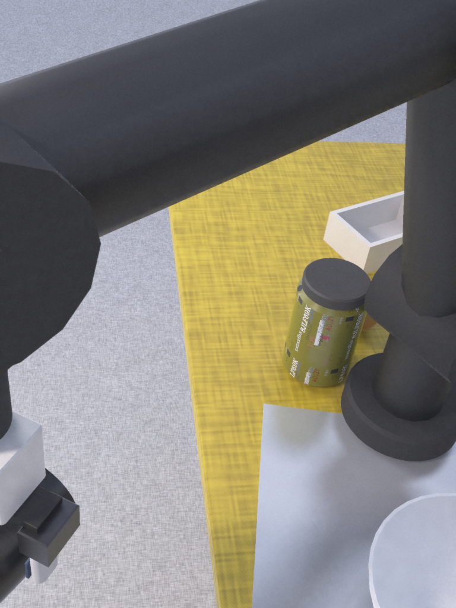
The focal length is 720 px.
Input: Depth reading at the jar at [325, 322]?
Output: Approximately 75.2 centimeters.
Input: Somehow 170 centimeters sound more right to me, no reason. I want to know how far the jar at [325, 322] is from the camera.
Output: Approximately 75.2 centimeters.
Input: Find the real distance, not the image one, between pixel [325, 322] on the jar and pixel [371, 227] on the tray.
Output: Approximately 36.3 centimeters.
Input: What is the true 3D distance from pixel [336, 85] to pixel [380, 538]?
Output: Approximately 41.6 centimeters.
